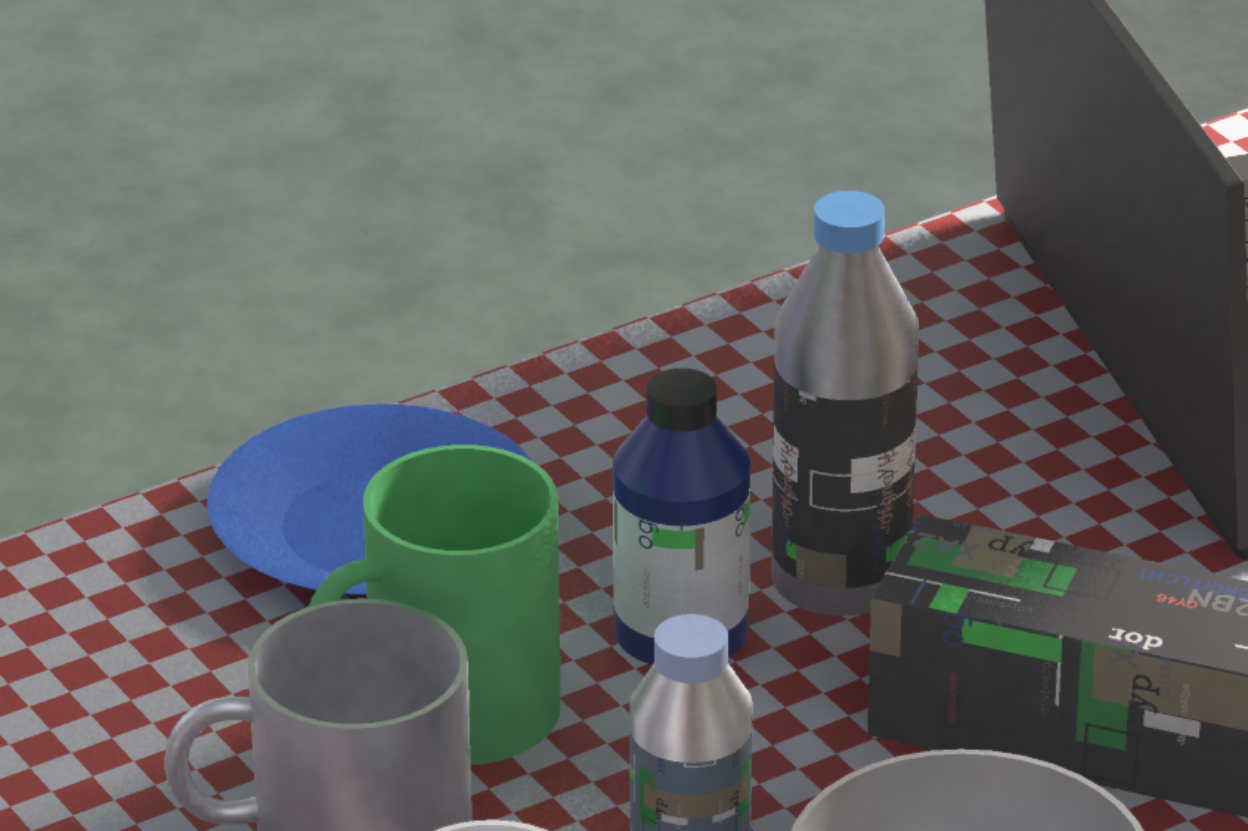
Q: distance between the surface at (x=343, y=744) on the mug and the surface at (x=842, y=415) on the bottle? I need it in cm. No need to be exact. 29
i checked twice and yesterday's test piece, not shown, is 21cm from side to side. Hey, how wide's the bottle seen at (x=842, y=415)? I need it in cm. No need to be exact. 6
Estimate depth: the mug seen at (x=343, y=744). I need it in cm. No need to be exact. 221
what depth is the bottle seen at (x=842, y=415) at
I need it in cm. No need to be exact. 236
